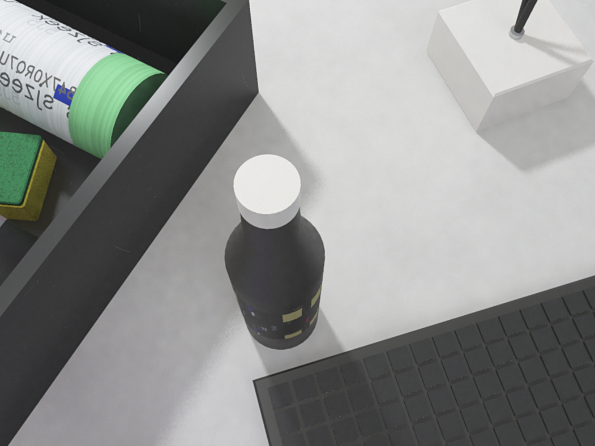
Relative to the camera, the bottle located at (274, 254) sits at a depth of 30.2 centimeters.
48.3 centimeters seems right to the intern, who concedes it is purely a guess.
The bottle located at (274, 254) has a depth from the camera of 30.2 centimeters.
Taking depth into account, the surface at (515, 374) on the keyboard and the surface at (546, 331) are 4.4 centimeters apart.
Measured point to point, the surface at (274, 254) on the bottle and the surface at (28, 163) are 28.3 centimeters apart.
